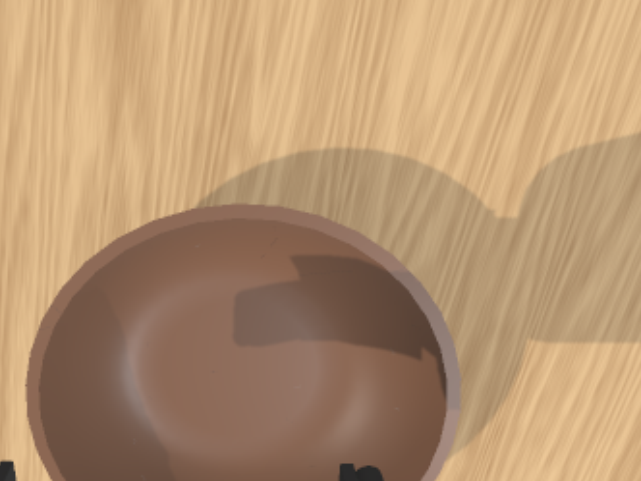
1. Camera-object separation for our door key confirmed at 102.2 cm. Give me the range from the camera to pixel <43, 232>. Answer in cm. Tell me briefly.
It's roughly 14.9 centimeters from the lens.
